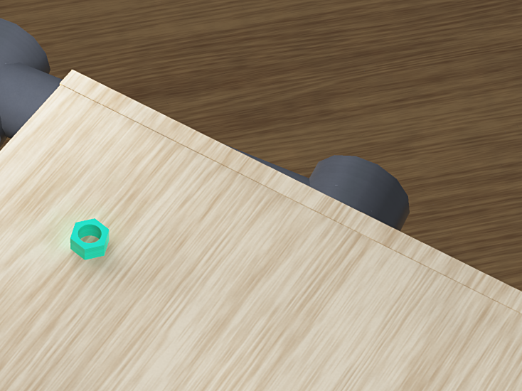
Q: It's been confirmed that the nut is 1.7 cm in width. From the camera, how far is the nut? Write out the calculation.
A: True size = 1.7 cm (your figure)
Opposite edges: (70, 239), (109, 239)
Size in the image = 109 - 70 = 39 px
Focal length ≈ 1840 px
Distance from the camera = focal length × true size / size in the image = 1840 × 1.7 / 39 = 80.2 cm
